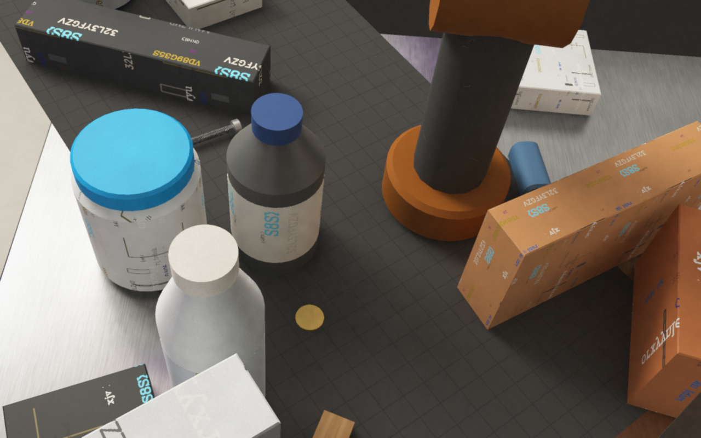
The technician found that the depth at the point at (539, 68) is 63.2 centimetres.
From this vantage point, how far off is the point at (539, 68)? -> 63.2 centimetres
